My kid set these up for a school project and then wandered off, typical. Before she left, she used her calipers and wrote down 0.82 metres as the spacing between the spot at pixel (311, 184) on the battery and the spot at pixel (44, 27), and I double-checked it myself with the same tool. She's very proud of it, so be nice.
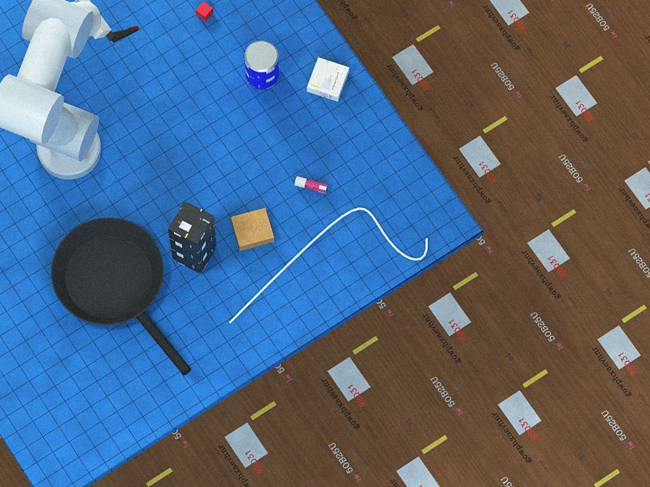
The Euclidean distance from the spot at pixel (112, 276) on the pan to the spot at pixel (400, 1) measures 1.77 metres.
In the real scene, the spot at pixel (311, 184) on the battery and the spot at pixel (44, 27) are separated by 0.82 metres, point to point.
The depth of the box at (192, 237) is 5.77 metres.
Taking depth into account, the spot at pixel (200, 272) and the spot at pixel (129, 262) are 0.18 metres apart.
